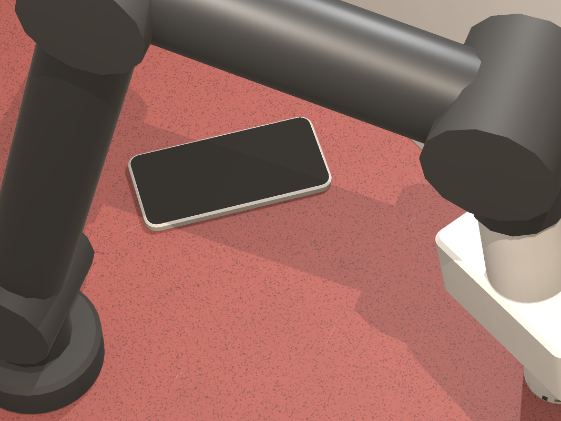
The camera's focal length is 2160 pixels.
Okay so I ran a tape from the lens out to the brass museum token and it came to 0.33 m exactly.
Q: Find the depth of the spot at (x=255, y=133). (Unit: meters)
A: 1.751
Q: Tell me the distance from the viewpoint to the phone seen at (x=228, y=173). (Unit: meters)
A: 1.728
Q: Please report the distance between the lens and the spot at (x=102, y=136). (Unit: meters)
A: 1.345
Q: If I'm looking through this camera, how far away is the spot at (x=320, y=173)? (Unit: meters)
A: 1.727
